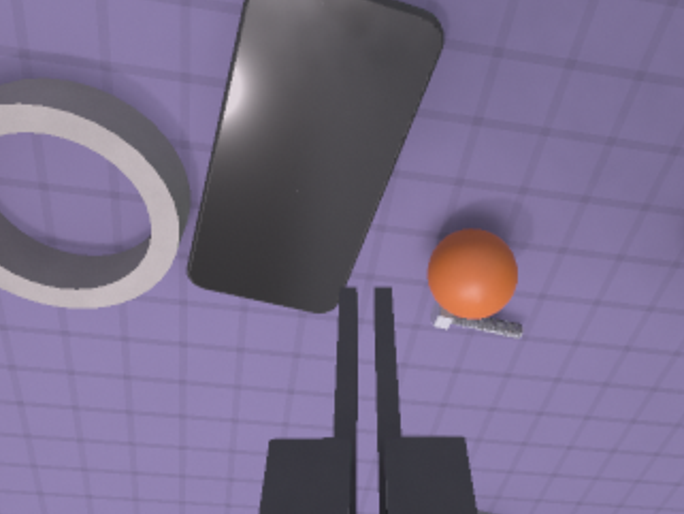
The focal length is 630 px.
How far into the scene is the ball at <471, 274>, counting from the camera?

26 cm

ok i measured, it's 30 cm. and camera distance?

30 cm

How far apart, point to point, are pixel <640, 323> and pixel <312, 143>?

23.4 cm

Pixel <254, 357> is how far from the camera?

39.5 cm

